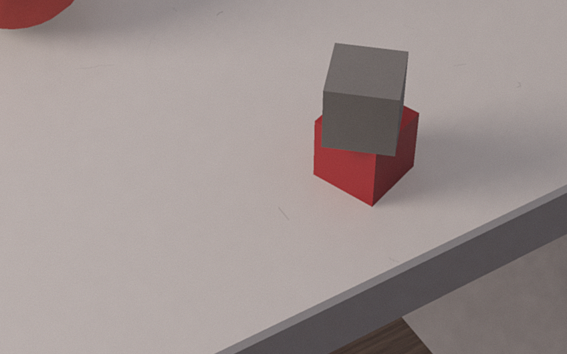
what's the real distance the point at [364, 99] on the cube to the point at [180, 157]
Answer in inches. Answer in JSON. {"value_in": 3.4}
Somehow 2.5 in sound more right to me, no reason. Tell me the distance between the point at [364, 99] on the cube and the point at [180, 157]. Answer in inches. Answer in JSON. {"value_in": 3.4}
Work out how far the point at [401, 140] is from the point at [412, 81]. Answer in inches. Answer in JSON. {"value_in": 2.4}
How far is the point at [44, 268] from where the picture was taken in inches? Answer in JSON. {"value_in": 15.9}
